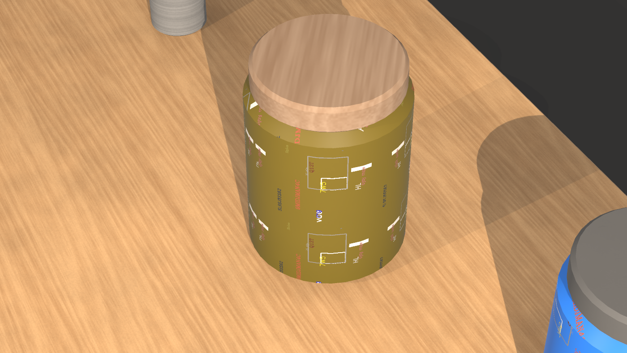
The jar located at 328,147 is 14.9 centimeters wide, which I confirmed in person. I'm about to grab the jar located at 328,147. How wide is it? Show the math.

Physical size ≈ 14.9 cm (given)
So the width is 14.9 cm.
